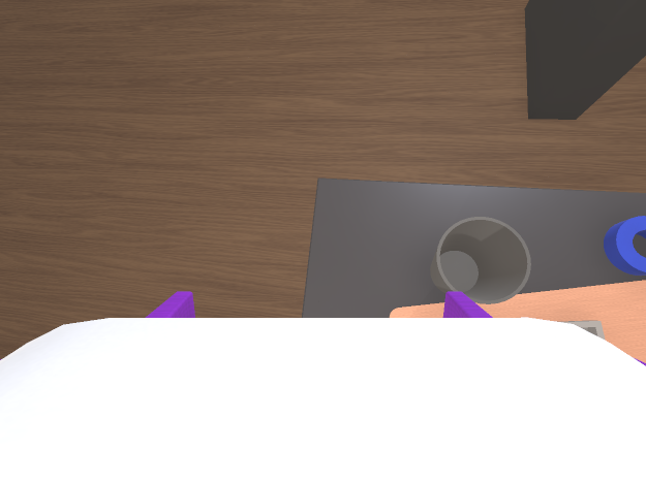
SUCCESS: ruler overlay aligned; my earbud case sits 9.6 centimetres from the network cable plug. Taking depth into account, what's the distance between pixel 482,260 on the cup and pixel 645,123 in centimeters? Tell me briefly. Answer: Approximately 149.9 centimetres.
